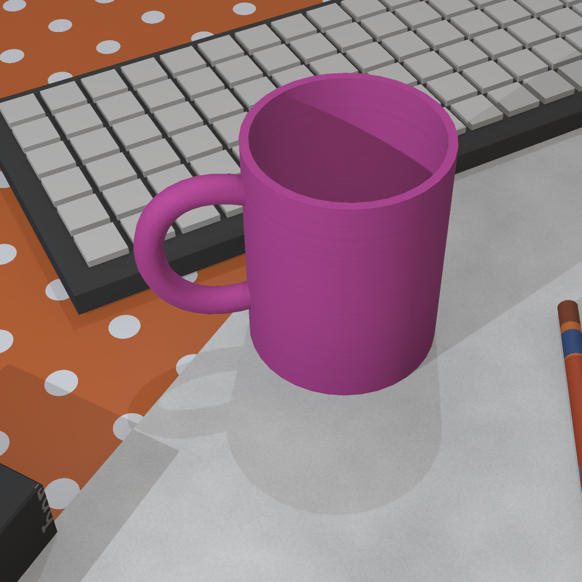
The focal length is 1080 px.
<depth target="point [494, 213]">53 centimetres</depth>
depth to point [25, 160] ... 54 centimetres
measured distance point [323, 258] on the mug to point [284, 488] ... 9 centimetres
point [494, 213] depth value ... 53 centimetres
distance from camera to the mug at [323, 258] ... 40 centimetres
